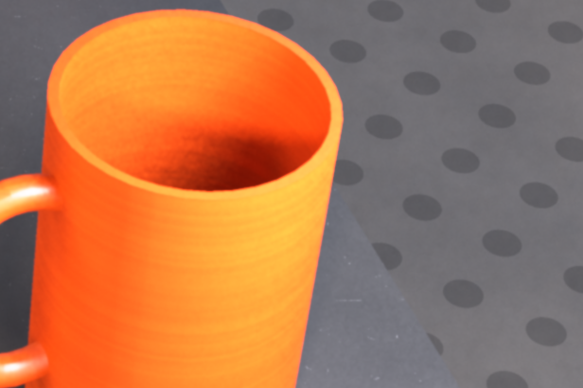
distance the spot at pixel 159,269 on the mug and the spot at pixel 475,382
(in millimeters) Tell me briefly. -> 539 millimetres
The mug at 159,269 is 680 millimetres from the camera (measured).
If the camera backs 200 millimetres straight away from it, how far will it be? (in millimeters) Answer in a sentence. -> Going by the figure you gave, it's 880 millimetres.
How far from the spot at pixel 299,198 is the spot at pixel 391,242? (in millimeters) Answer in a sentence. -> I get 588 millimetres.
